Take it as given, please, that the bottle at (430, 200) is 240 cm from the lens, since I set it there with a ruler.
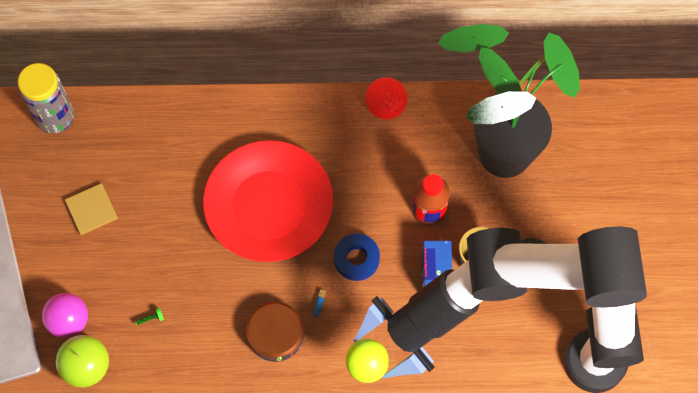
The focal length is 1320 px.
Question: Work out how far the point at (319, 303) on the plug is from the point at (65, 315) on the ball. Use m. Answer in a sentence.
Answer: It comes to 0.46 m.

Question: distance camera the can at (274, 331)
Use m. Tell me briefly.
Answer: Depth: 2.38 m.

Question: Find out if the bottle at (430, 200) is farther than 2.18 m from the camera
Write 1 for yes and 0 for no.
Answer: 1

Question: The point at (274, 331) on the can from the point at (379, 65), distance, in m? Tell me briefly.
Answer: Straight line: 0.91 m.

